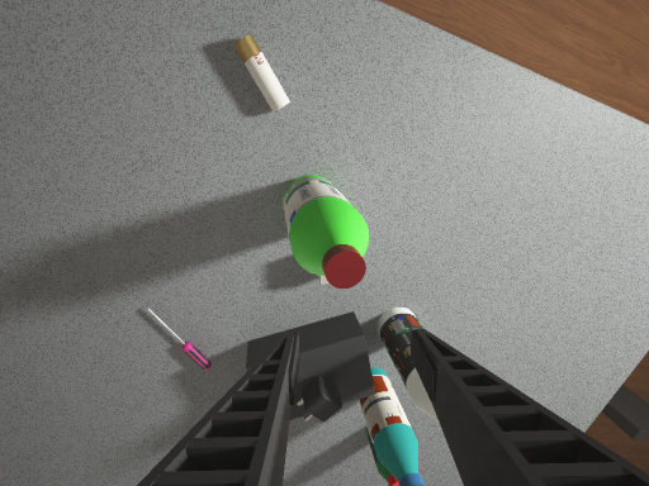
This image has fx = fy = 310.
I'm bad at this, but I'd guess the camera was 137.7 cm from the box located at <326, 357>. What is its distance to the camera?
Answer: 41.8 cm
